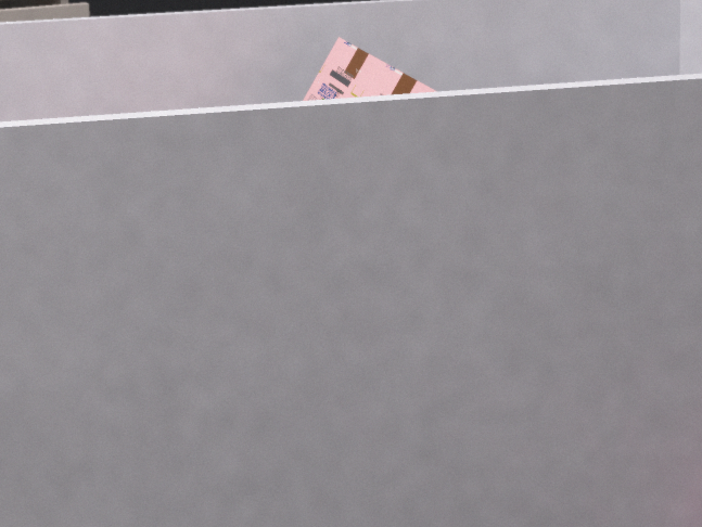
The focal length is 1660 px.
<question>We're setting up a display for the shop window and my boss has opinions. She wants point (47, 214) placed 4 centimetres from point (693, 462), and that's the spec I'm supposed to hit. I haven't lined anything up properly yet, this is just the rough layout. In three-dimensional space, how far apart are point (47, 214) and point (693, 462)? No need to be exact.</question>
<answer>~26 centimetres</answer>
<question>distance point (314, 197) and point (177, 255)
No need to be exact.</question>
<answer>~5 centimetres</answer>
